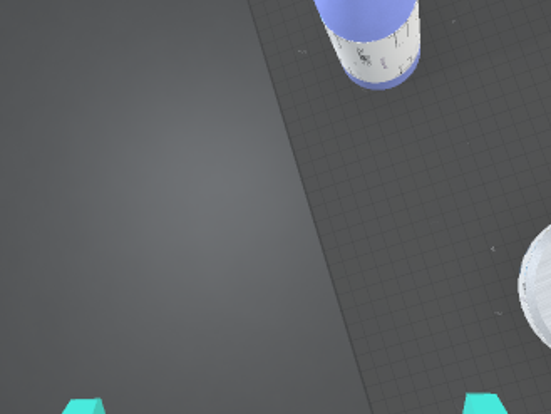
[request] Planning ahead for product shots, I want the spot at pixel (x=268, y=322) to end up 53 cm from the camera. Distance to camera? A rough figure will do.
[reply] 115 cm
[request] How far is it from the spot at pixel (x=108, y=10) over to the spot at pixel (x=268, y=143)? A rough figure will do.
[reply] 45 cm
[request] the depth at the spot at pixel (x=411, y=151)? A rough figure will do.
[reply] 37 cm
